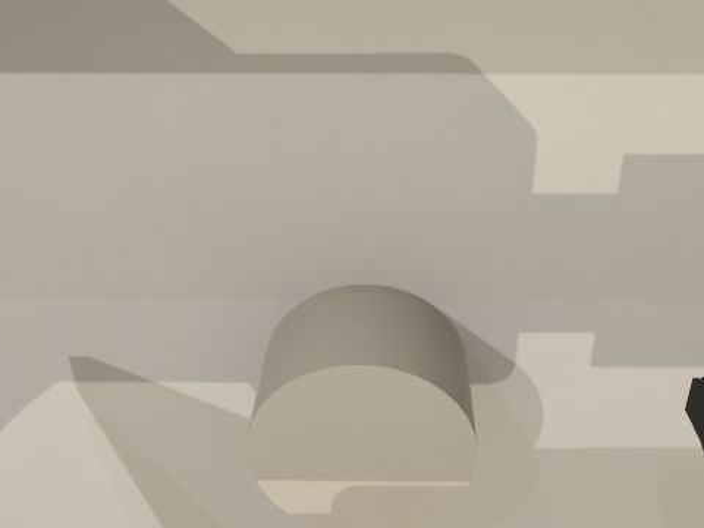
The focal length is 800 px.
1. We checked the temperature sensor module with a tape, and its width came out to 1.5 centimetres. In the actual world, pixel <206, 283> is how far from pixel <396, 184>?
~3.6 centimetres
